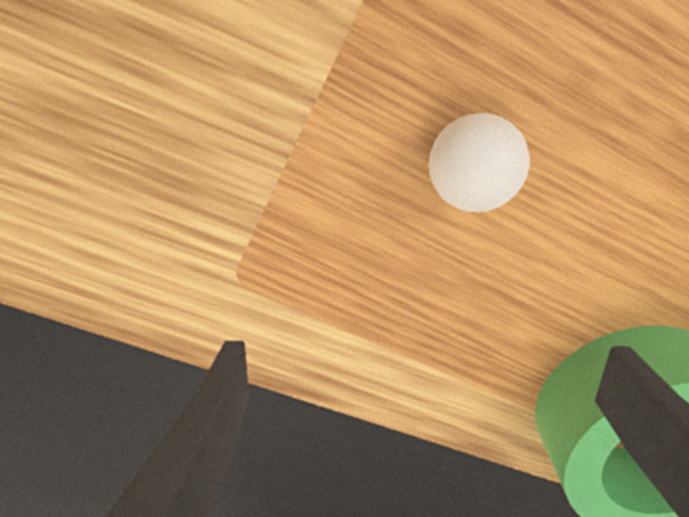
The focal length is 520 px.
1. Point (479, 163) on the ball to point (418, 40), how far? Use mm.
64 mm
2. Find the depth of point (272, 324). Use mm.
293 mm
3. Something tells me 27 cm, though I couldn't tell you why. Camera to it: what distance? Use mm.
293 mm
